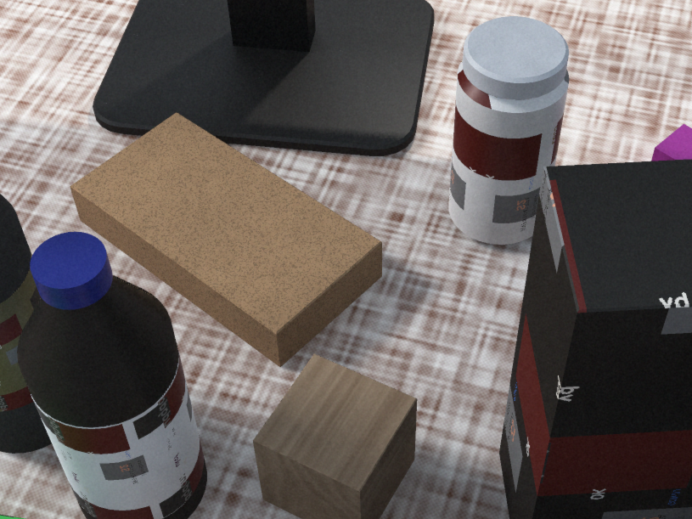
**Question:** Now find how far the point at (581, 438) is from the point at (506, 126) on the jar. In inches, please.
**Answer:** 8.4 in

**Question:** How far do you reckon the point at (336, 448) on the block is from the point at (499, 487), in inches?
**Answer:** Approximately 3.9 in.

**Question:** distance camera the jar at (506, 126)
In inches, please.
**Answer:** Roughly 23.3 in.

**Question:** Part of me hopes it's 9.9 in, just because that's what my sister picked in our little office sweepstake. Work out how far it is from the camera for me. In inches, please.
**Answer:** It's 23.3 in away.

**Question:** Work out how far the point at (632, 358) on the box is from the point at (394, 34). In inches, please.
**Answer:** About 17.7 in, straight-line.

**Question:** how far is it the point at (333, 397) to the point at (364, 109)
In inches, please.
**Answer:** It comes to 10.5 in.

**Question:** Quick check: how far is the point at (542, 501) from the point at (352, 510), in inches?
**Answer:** Approximately 3.7 in.

